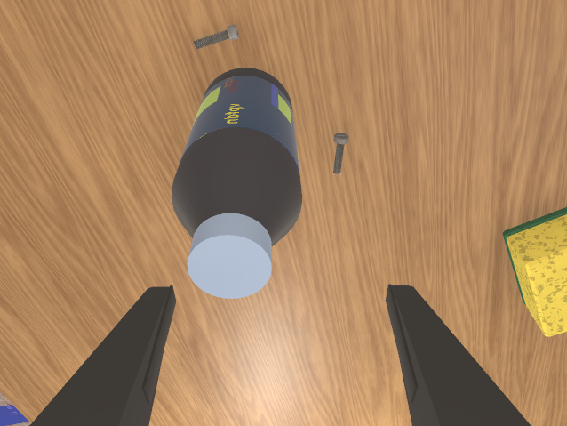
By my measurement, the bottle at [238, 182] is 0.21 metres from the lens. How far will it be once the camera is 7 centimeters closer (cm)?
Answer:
14 centimeters.
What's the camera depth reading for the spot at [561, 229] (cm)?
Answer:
Roughly 38.3 centimeters.
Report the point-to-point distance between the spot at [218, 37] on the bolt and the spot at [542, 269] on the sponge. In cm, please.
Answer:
Roughly 32 centimeters.
